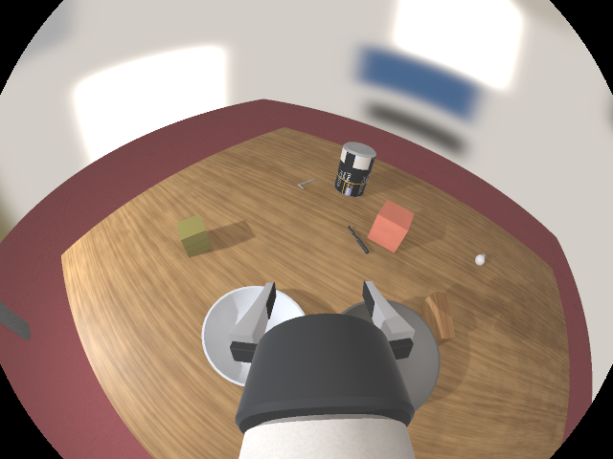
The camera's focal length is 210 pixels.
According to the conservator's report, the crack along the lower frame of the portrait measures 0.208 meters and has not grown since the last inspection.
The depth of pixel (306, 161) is 0.568 meters.
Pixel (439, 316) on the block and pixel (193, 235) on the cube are 0.374 meters apart.
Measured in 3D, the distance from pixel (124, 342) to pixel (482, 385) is 0.54 meters.
